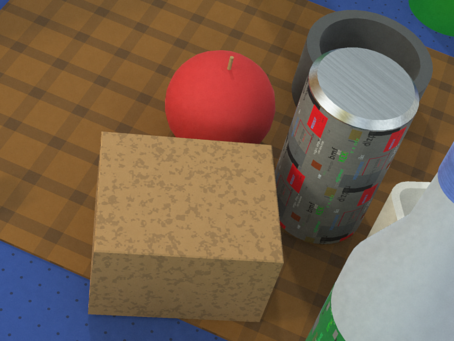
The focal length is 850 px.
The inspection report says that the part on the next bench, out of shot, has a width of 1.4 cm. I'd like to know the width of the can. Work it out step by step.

Depth ≈ 51.3 cm
Opposite edges: (291, 122), (387, 170)
Apparent size = sqrt((387 - 291)^2 + (170 - 122)^2) = 107 px
Physical size = depth * apparent size / focal length = 51.3 * 107 / 850 = 6.5 cm
